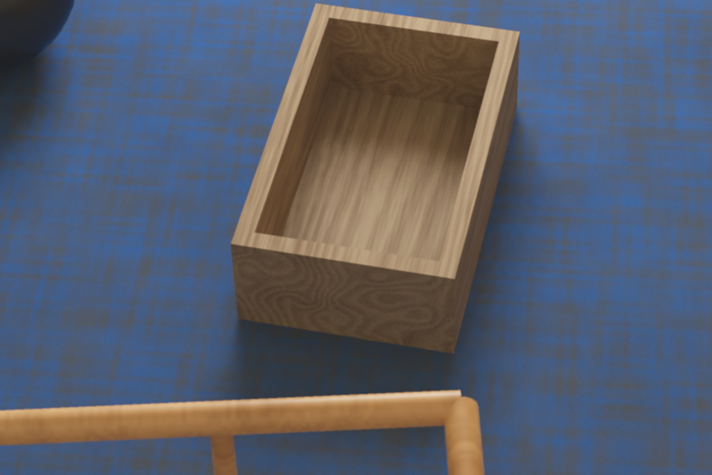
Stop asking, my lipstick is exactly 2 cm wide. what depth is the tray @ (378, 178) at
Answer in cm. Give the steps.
Real span ≈ 7.5 cm
Edge pixels: (265, 146), (491, 204)
Apparent span = √((491 - 265)² + (204 - 146)²) = 233 px
Focal length ≈ 2340 px
Depth = focal length · real span / apparent span = 2340 · 7.5 / 233 = 75.3 cm
